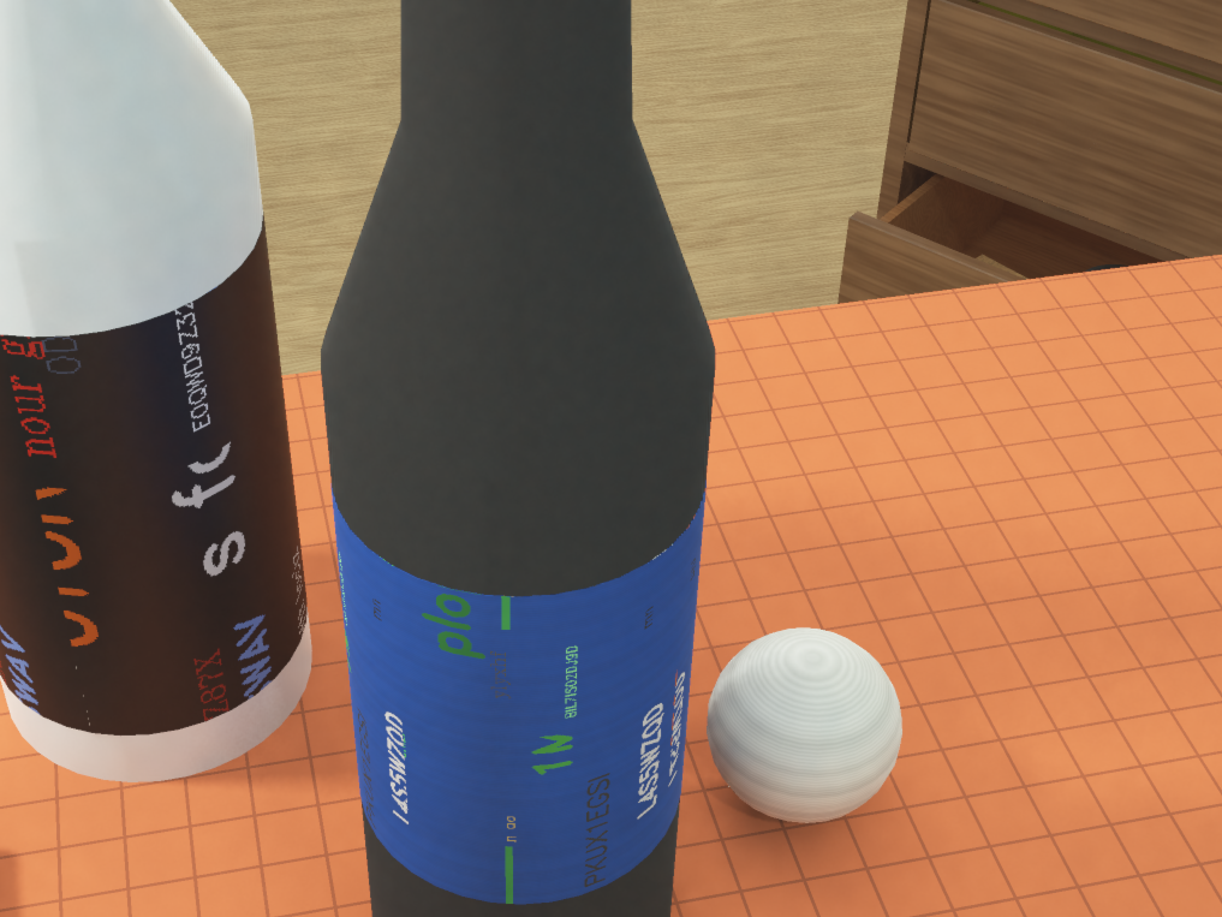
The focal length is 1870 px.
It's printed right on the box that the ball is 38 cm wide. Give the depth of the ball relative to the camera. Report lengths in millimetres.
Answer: About 366mm.
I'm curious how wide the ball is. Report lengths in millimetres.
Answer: That 38 cm doesn't fit this picture. I'd estimate 38mm.
